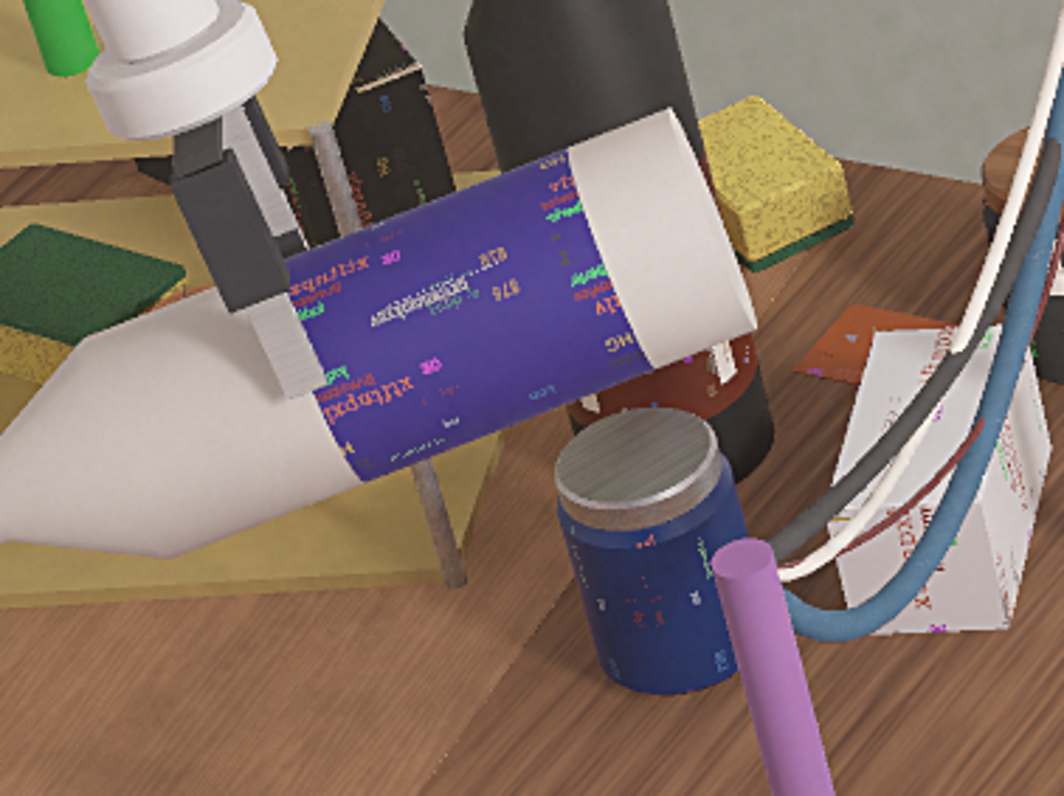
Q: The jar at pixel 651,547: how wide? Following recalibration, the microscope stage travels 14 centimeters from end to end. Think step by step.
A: Distance ≈ 210.5 cm
Endpoints: (574, 575), (745, 527)
Span in the image = √((745 - 574)² + (575 - 527)²) = 178 px
Focal length ≈ 5070 px
Real span = distance × span in the image / focal length = 210.5 × 178 / 5070 = 7.4 cm
